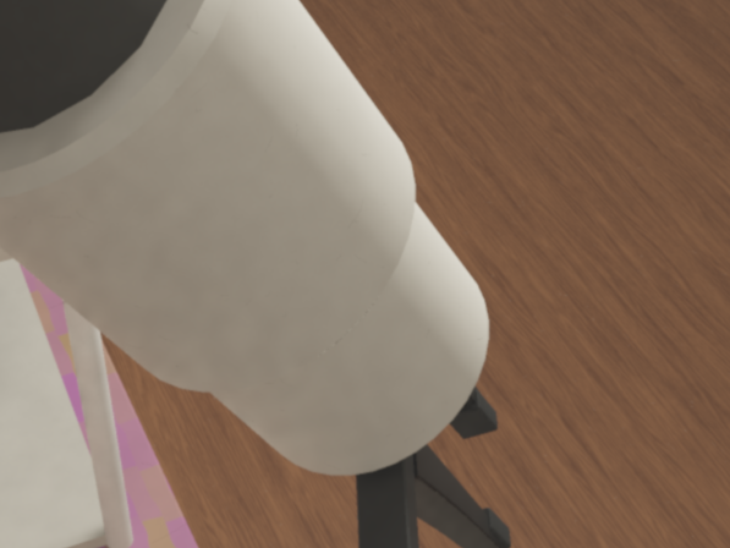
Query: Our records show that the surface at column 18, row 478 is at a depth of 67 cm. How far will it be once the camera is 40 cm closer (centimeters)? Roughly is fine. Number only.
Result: 27
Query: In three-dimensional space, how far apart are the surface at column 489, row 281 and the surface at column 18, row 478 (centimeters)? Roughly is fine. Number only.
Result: 122
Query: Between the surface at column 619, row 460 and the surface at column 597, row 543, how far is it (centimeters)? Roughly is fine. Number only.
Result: 12
